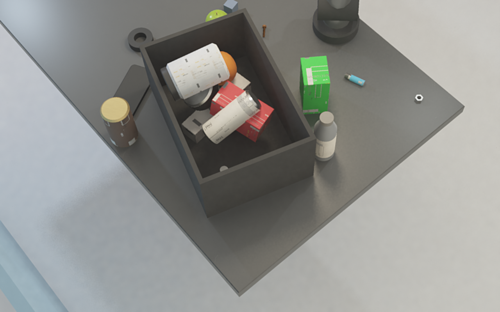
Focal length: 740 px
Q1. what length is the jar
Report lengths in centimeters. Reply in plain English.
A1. The span of the jar along its longest direction is 13 centimeters.

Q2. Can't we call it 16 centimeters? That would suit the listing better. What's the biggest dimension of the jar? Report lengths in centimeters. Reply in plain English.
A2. The true length of the jar, not its pixel size, is 13 centimeters.

